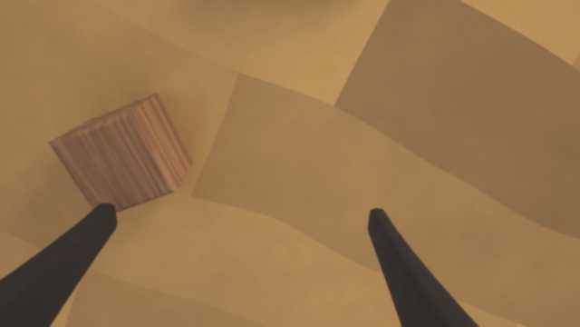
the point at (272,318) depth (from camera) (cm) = 18
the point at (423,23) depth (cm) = 13
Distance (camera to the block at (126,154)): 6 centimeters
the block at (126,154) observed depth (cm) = 6
